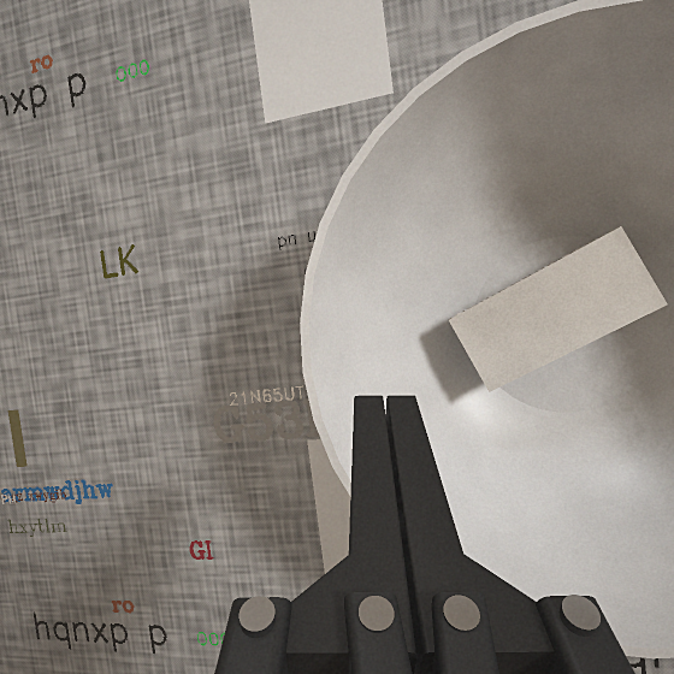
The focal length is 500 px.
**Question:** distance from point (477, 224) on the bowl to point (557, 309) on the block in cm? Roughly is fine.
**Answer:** 5cm

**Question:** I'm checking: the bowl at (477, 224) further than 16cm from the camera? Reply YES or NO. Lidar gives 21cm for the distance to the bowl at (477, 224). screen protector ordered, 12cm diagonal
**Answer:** YES

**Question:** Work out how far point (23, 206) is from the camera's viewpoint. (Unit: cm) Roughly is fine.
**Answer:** 28cm

